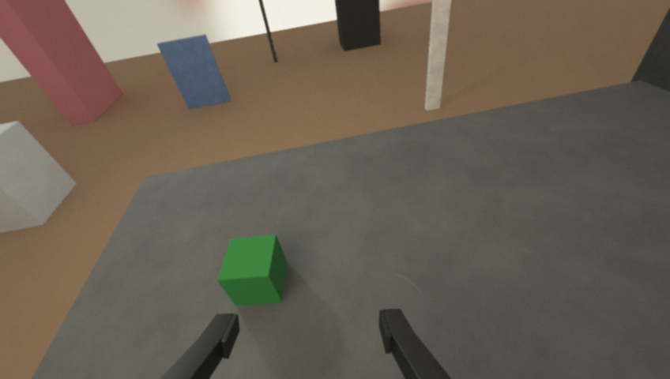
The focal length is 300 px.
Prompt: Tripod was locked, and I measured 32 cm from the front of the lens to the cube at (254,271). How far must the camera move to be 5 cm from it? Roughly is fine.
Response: That comes to 27 cm.

